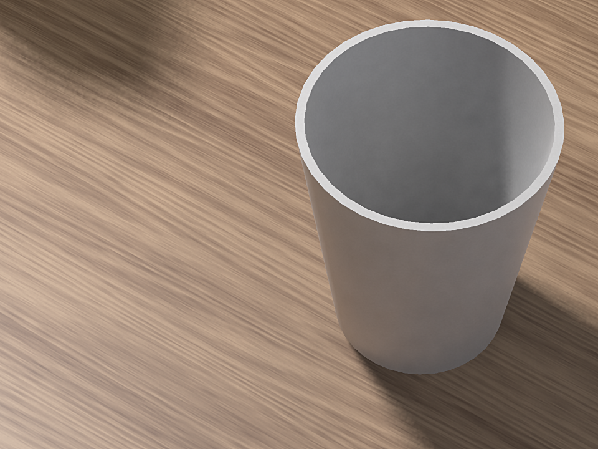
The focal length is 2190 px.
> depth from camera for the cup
76.7 cm.
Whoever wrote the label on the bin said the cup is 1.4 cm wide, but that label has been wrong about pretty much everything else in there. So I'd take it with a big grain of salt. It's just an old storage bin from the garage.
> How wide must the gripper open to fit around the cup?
8.1 cm.
